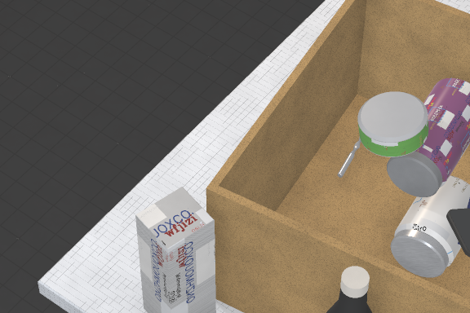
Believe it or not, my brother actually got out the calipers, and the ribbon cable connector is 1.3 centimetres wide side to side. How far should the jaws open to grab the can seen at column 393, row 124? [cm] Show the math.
Distance ≈ 175.1 cm
Edges: (358, 124), (427, 124)
Apparent span = 427 − 358 = 69 px
Focal length ≈ 1450 px
Real span = distance × apparent span ÷ focal length = 175.1 × 69 ÷ 1450 = 8.3 cm
